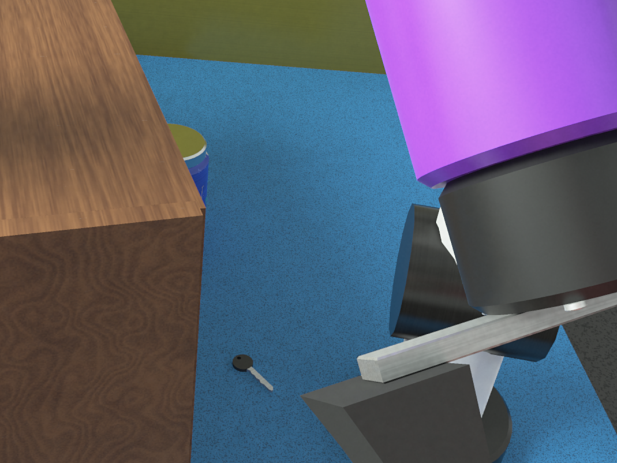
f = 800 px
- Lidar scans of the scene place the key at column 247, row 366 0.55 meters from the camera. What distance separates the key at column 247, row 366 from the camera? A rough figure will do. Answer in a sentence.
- In camera coordinates, the key at column 247, row 366 has a depth of 0.55 meters.
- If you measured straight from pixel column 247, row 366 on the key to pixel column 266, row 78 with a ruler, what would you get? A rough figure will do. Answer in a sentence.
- Going straight from pixel column 247, row 366 on the key to pixel column 266, row 78 covers 0.48 meters.
